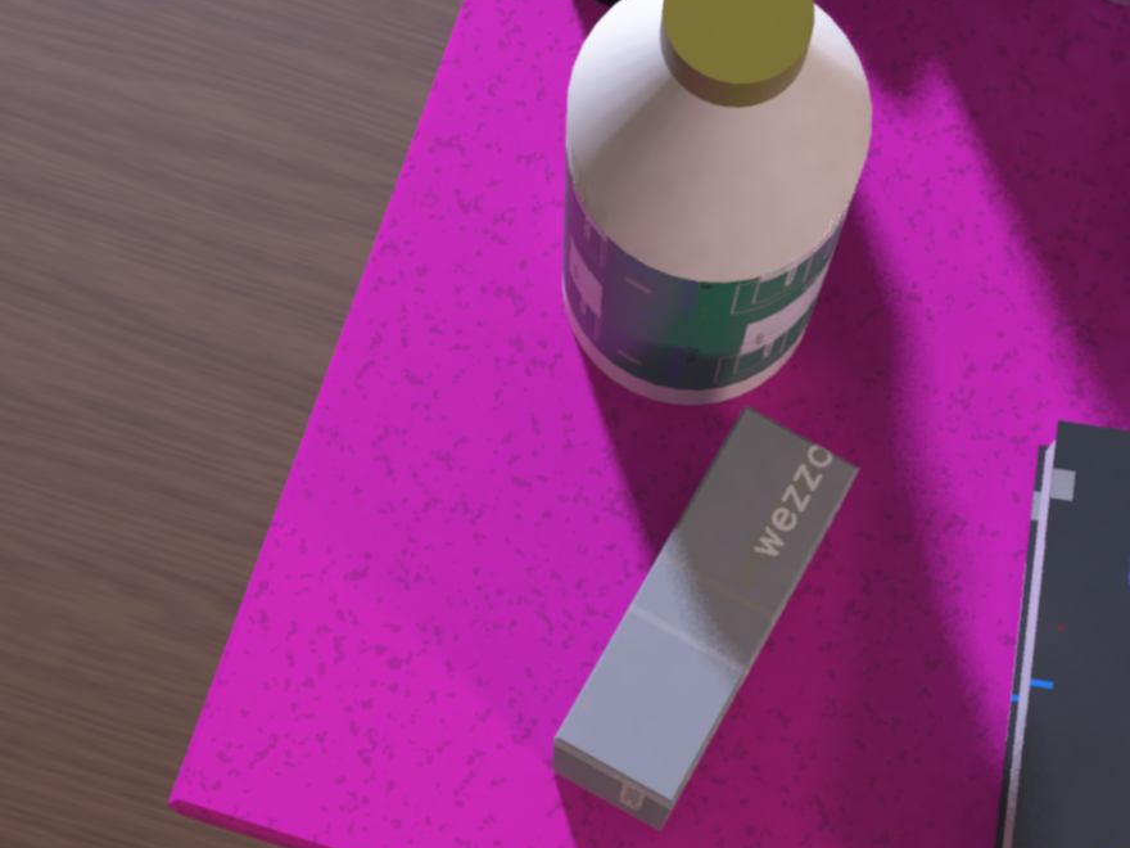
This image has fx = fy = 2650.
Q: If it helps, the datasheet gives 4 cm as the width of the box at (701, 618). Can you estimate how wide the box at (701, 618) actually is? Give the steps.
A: True span ≈ 4.0 cm (your figure)
Answer: 4.0 cm
